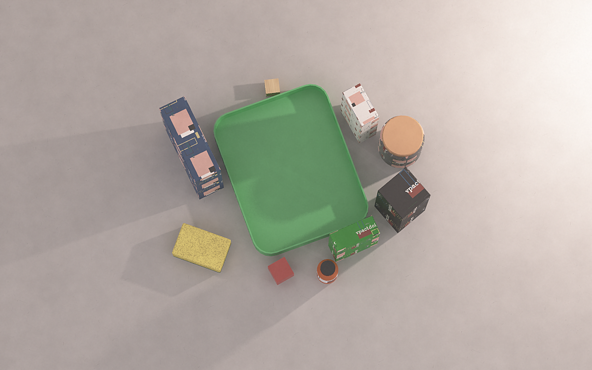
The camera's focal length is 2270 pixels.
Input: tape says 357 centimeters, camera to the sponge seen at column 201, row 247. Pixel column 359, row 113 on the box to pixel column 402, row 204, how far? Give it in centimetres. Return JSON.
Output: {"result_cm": 16}
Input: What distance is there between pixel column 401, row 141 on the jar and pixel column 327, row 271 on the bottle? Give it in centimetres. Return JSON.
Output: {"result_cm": 23}
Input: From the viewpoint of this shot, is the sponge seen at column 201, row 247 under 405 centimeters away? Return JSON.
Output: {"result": true}
